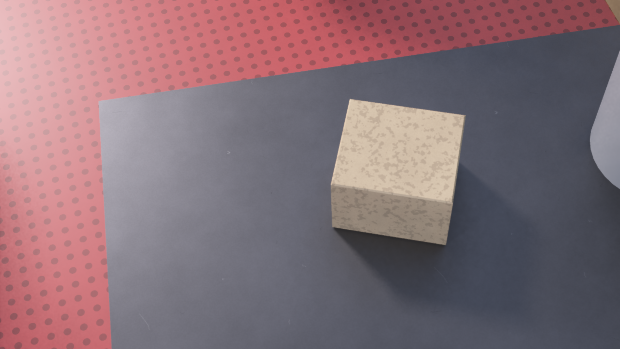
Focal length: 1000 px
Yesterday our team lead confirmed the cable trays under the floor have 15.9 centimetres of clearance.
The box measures 6.6 centimetres across.
